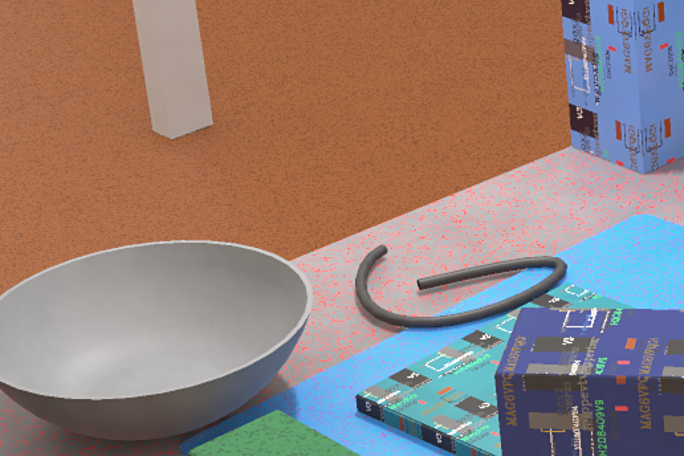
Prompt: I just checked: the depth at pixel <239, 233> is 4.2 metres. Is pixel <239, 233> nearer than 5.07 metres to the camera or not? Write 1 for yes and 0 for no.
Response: 1

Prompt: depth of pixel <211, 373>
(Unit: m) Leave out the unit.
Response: 1.73

